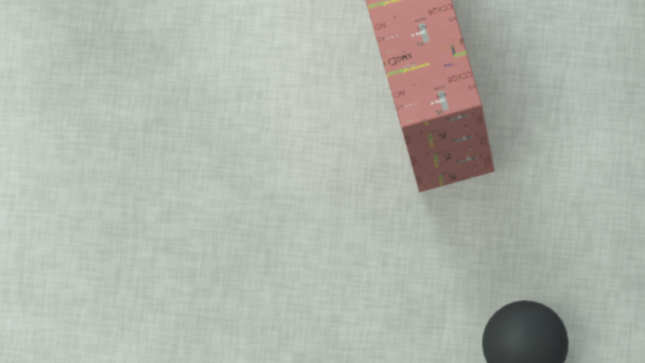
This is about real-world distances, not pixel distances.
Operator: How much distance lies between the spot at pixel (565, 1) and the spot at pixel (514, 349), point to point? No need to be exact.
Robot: approx. 0.3m
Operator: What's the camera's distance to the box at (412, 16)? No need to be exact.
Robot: approx. 2.6m
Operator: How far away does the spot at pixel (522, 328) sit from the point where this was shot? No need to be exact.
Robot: approx. 2.6m
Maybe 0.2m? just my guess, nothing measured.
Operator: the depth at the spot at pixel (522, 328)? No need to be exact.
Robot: approx. 2.6m
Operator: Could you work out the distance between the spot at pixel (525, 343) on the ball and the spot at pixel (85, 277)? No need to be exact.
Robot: approx. 0.3m
